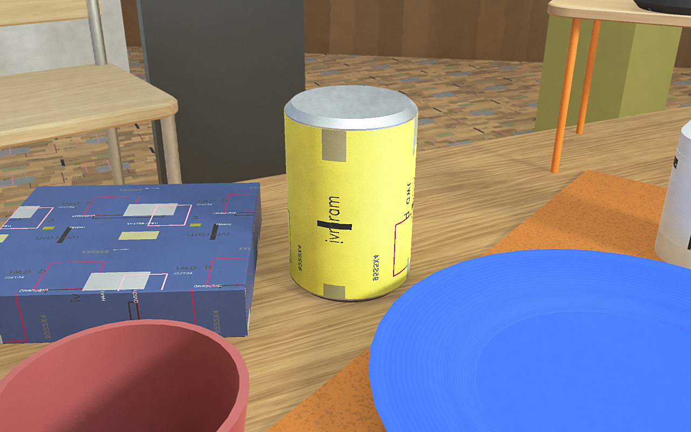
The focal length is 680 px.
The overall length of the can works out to 12.5 centimeters.
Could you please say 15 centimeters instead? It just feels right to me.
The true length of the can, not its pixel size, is 12.5 centimeters.
